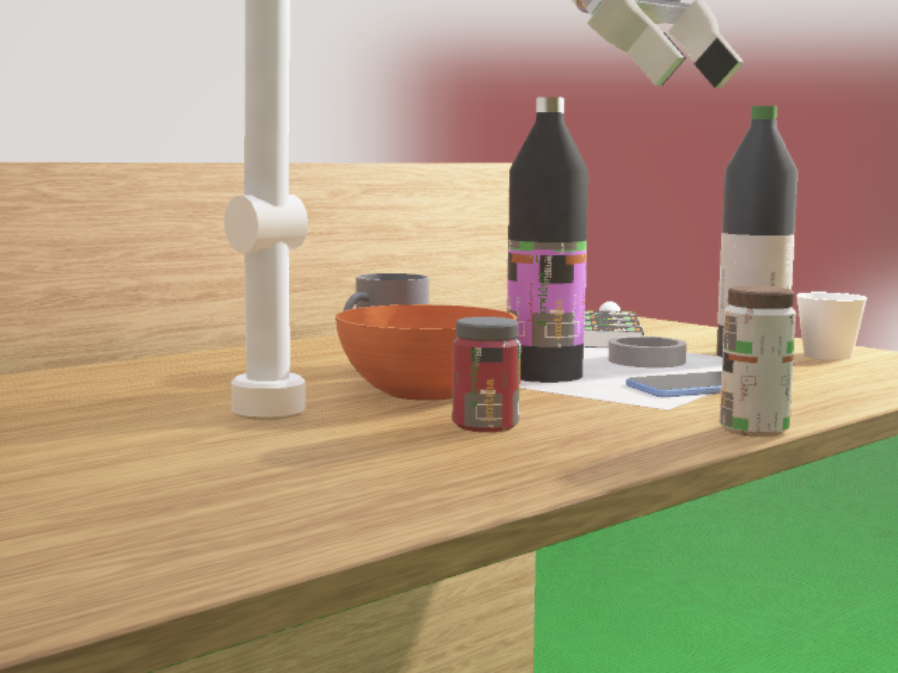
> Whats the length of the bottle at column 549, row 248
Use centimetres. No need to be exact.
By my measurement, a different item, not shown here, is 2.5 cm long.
31 cm.
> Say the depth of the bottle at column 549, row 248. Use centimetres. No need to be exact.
129 cm.
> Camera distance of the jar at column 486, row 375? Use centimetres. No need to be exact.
106 cm.
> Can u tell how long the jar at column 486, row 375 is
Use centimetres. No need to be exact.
10 cm.
